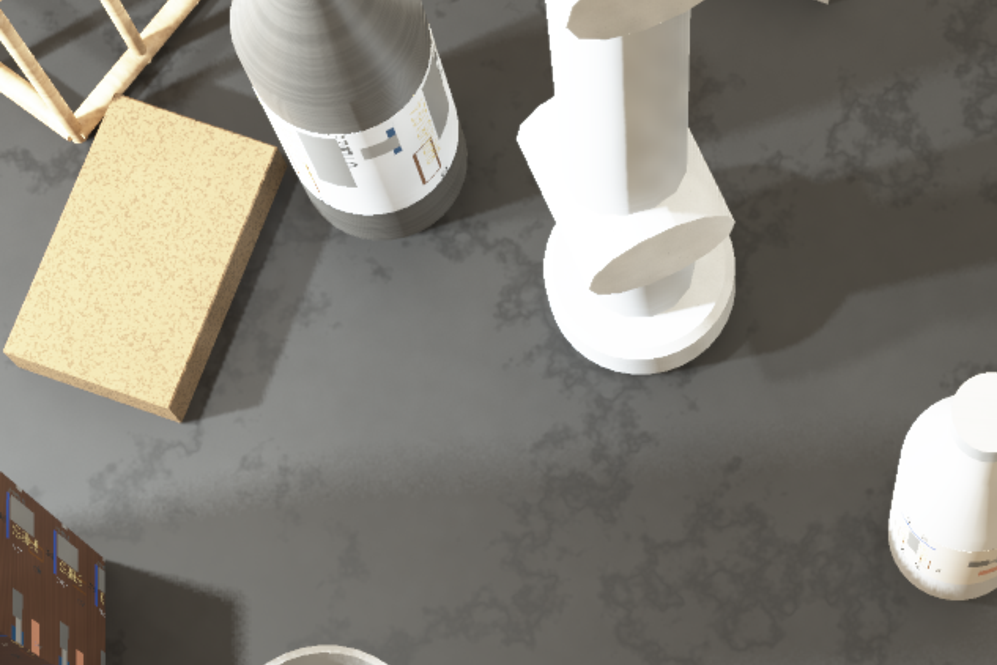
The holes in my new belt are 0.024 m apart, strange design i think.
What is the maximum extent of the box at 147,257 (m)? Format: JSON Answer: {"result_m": 0.131}
